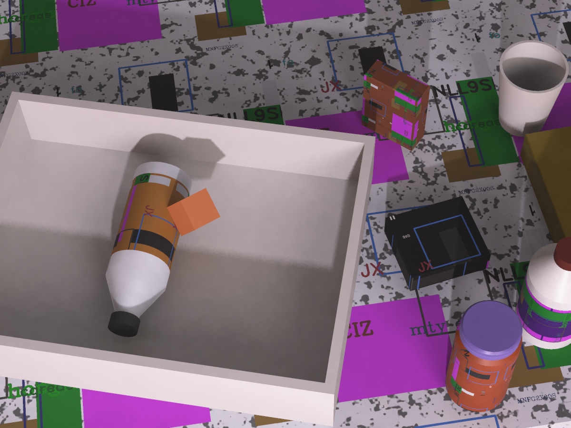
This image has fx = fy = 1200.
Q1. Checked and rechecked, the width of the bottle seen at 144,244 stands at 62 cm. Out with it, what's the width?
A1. That 62 cm doesn't fit this picture. I'd estimate 62 mm.

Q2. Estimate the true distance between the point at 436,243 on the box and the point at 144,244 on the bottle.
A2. I get 302 mm.

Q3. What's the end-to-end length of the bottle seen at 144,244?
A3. Probably 191 mm.

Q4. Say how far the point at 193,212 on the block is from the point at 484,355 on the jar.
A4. 333 mm

